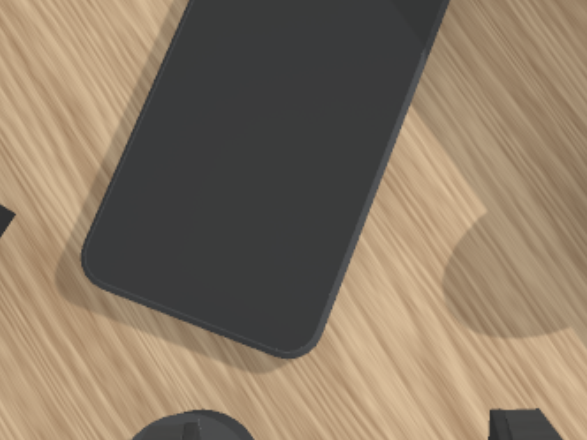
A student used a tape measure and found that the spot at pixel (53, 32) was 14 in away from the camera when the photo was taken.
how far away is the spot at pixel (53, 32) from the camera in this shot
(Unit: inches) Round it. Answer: 14 in
